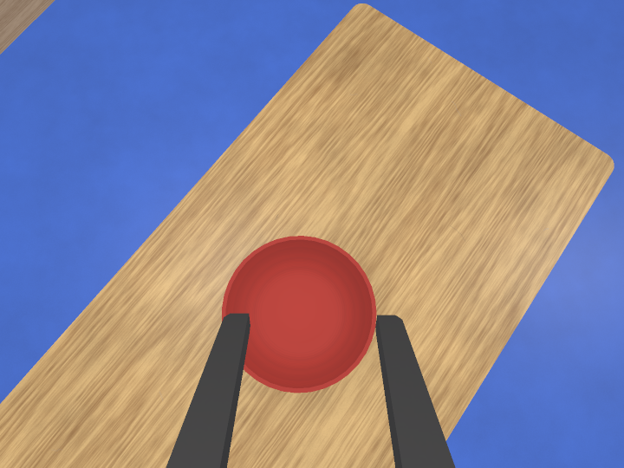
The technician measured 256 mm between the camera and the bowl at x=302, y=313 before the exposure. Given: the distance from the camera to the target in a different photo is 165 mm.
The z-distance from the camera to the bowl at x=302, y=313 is 256 mm.
